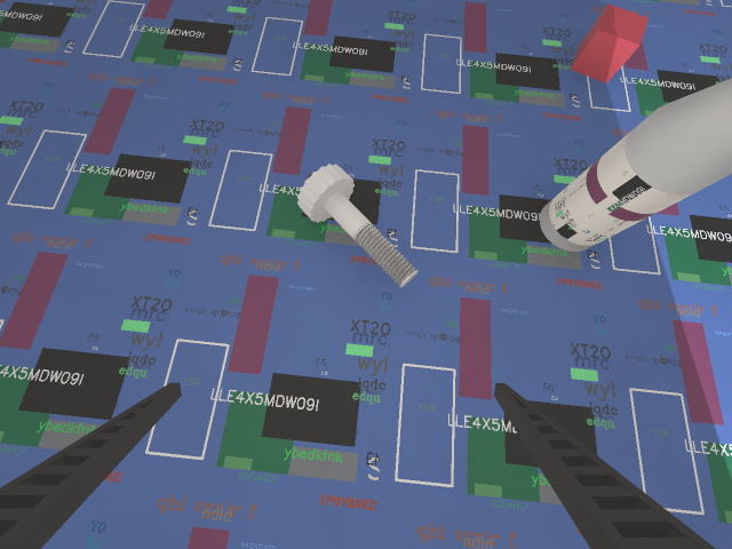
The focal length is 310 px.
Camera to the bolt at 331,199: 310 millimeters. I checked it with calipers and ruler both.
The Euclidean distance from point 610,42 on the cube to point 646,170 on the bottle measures 273 millimeters.
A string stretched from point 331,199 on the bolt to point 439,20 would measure 350 millimeters.
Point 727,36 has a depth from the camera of 453 millimeters.
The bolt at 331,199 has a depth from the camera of 310 millimeters.
